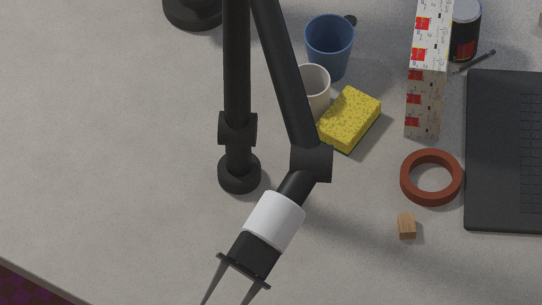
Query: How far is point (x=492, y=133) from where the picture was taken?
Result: Approx. 3.46 meters
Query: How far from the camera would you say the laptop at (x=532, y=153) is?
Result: Approx. 3.43 meters
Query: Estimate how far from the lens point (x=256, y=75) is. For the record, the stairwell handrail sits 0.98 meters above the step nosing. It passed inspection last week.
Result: Approx. 3.55 meters
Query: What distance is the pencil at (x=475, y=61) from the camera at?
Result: Approx. 3.55 meters
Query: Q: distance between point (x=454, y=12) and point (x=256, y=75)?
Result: Approx. 0.37 meters
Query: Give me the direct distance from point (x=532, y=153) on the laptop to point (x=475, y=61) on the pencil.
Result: Approx. 0.22 meters
